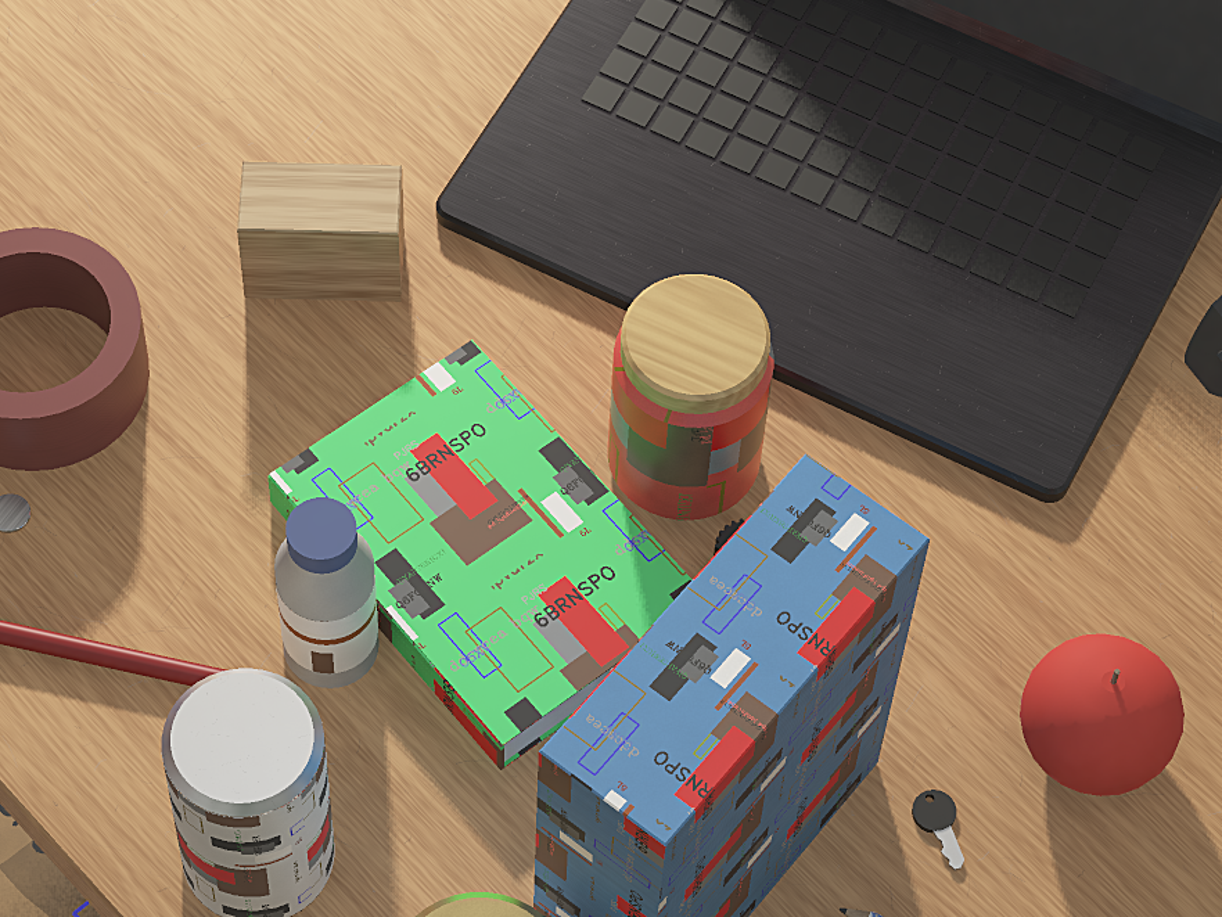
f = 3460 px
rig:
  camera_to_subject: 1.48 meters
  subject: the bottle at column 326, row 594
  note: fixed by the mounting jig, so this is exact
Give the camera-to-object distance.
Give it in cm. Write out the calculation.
Depth = 148.0 cm (as stated)
Answer: 148.0 cm
